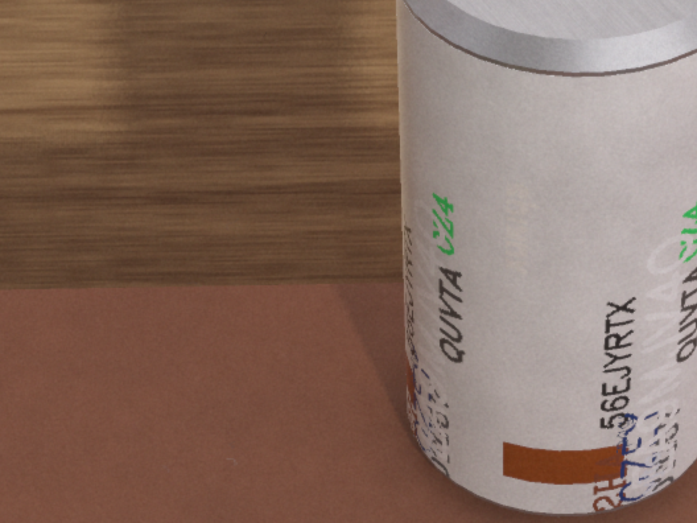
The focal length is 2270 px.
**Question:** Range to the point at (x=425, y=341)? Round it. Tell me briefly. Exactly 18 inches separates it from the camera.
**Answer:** According to the information above, 18 inches.

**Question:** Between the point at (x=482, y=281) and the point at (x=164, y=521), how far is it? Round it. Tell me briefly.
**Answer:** 4 inches

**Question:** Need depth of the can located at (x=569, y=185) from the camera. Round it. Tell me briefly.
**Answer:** 16 inches from the camera.

